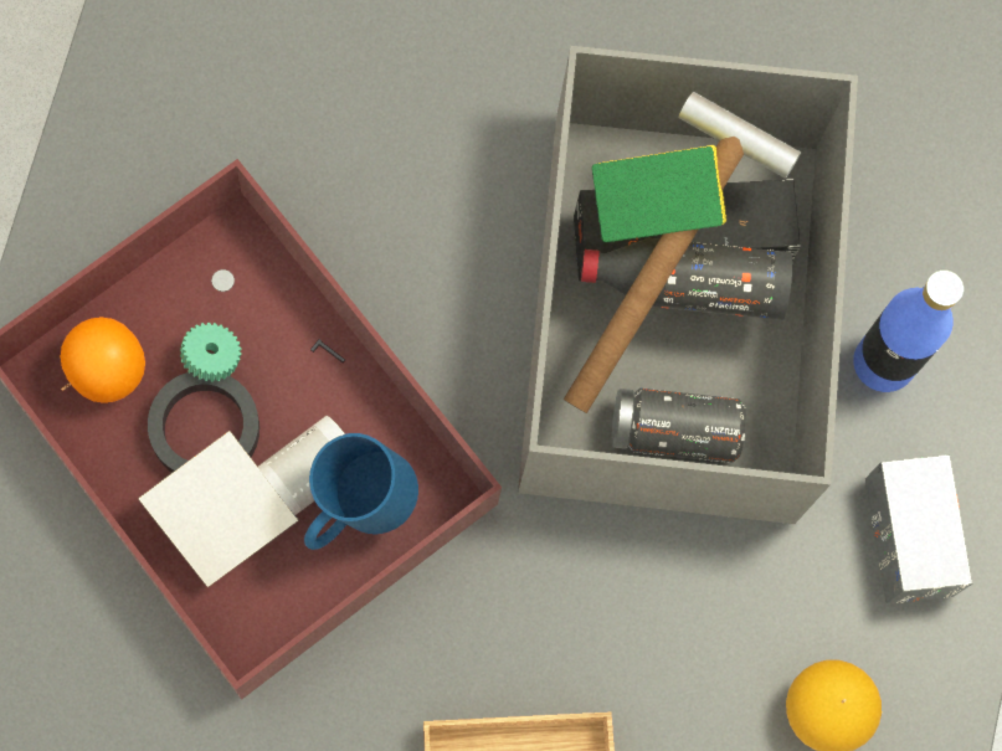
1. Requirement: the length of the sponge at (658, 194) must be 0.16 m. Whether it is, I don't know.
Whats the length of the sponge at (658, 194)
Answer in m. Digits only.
0.11
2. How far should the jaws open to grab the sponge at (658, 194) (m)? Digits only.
0.07
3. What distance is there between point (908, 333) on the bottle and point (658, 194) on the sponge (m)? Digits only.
0.25
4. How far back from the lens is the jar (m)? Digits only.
2
